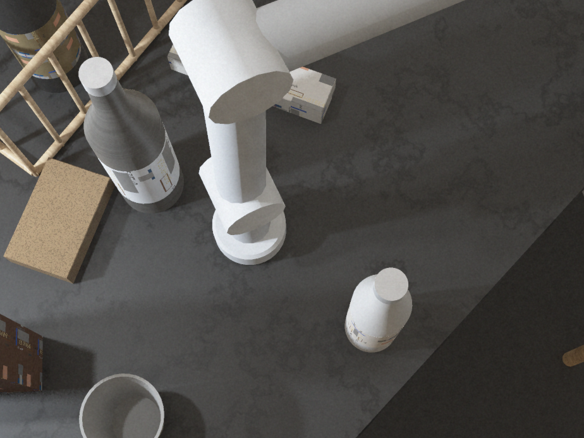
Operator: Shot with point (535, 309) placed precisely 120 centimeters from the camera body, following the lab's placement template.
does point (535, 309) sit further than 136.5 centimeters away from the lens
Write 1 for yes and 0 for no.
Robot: 0
